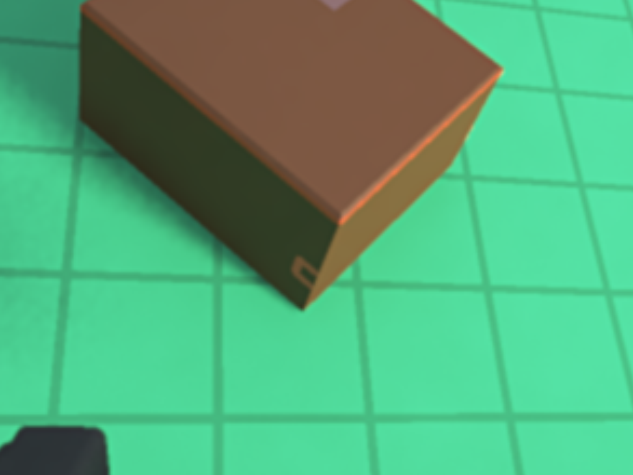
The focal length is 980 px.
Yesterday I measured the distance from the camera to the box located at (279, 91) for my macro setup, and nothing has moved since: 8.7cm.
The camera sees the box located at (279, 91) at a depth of 8.7cm.
